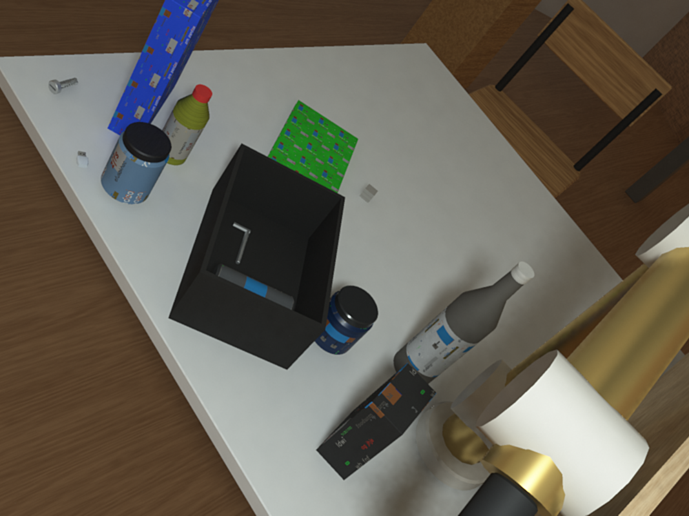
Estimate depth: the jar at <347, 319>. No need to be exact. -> 1.2 m
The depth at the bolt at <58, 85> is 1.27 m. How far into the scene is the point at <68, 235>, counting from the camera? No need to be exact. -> 1.93 m
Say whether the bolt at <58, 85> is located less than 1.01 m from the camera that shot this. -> no
